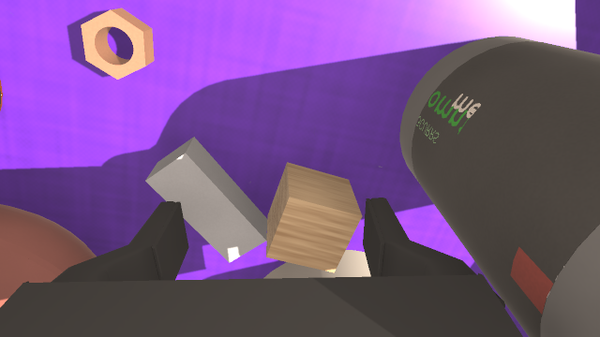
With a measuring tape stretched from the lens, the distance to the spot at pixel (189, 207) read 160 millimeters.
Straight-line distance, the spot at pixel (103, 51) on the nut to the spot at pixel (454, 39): 139 millimeters.
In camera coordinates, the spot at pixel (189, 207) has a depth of 160 millimeters.
